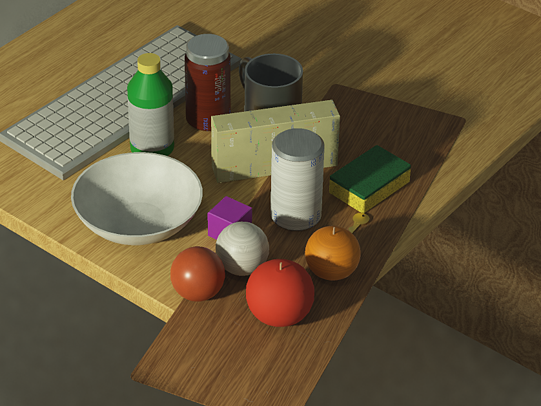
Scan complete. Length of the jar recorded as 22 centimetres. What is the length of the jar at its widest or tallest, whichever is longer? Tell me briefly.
Using the given value, 22 centimetres.
